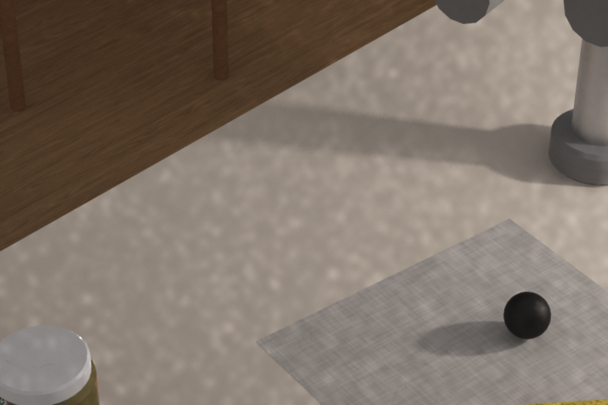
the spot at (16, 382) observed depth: 1.191 meters
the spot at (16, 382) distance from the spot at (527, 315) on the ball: 0.445 meters
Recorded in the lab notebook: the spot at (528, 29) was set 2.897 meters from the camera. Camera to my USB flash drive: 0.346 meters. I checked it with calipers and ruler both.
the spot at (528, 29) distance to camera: 2.897 meters
